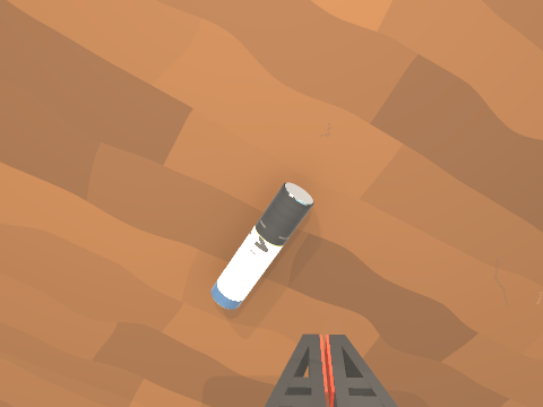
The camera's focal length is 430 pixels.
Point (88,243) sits 13.9 centimeters from the camera.
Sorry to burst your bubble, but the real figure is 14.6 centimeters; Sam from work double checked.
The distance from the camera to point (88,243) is 14.6 centimeters.
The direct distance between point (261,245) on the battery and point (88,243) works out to 6 centimeters.
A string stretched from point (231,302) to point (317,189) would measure 4.6 centimeters.
